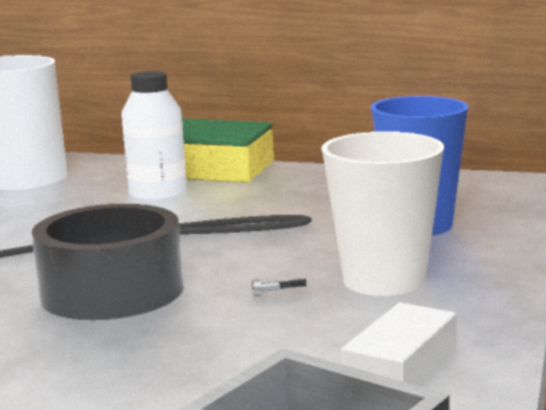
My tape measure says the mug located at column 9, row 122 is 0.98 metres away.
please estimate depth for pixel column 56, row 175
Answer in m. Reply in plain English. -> That's 1.015 metres.
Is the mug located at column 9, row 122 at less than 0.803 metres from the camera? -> no
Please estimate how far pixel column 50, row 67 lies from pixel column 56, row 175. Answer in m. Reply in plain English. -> Straight line: 0.096 metres.
